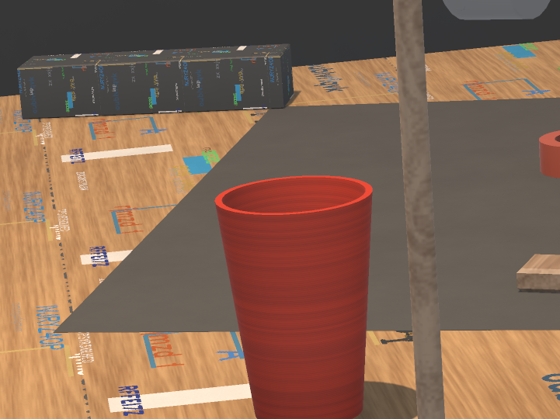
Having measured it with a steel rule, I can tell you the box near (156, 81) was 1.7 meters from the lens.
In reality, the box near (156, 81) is 0.04 meters wide.
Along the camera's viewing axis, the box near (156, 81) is 1.7 meters out.
